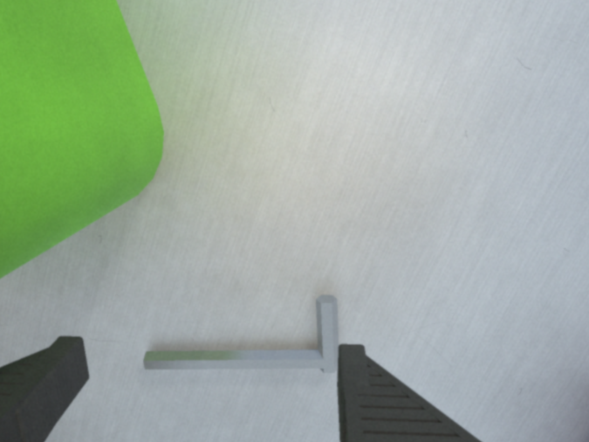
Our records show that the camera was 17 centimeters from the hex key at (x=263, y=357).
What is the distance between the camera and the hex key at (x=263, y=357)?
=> 17 centimeters
